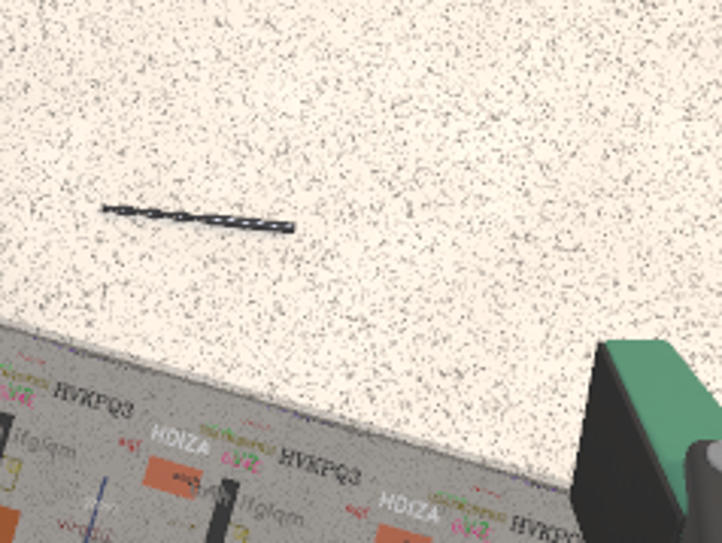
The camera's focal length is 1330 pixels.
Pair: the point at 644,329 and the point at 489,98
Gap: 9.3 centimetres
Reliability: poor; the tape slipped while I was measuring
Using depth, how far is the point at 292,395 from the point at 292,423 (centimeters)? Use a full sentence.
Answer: In the real scene, the point at 292,395 and the point at 292,423 are separated by 80 centimetres, point to point.
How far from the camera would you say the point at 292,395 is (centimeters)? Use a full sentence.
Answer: The distance from the camera to the point at 292,395 is 36 centimetres.
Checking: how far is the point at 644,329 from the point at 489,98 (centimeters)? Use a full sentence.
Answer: The Euclidean distance from the point at 644,329 to the point at 489,98 measures 7.6 centimetres.
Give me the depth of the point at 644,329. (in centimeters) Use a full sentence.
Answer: Relative to the camera, the point at 644,329 sits at a depth of 37.1 centimetres.
